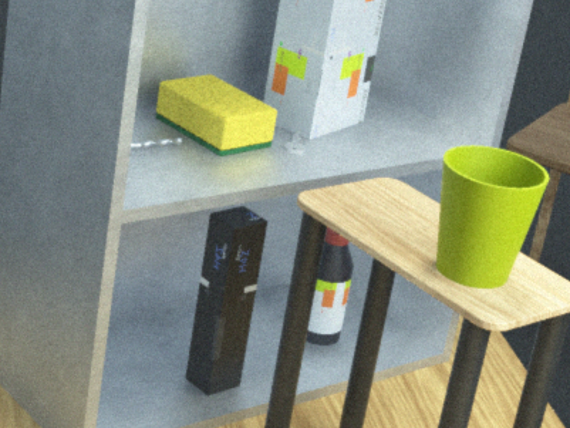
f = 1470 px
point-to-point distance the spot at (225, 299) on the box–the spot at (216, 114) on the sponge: 19 centimetres
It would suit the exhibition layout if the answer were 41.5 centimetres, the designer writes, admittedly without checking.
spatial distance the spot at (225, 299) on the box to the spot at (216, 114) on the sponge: 19 centimetres
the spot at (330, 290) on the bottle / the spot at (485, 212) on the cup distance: 47.9 centimetres
